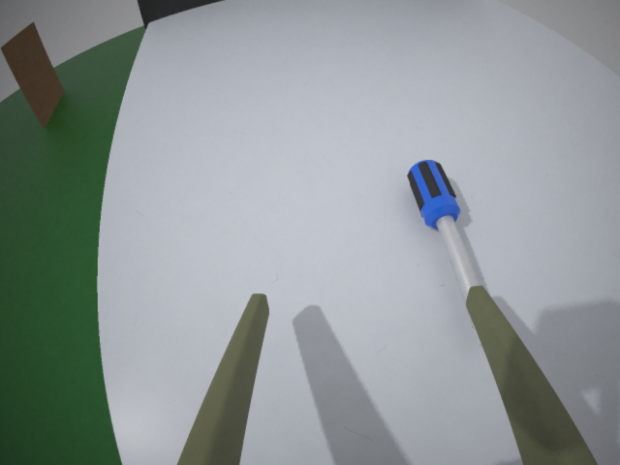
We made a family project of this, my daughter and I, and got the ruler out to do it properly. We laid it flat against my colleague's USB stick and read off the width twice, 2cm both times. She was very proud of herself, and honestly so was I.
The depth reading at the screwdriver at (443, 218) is 16cm.
